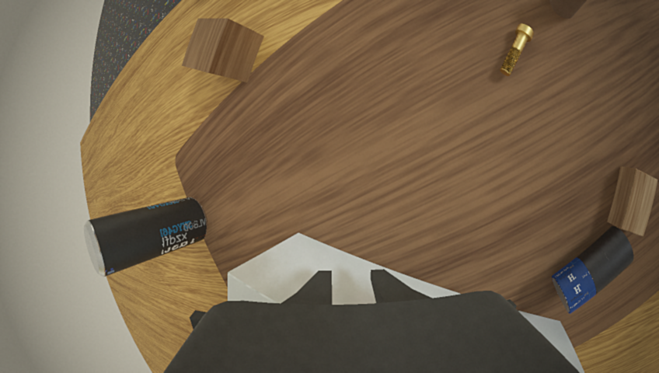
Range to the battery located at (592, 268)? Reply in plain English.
Close to 92 mm.
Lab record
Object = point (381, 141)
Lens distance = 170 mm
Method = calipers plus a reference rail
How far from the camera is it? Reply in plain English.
From what you told me, 170 mm.
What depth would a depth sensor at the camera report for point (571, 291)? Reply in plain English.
98 mm.
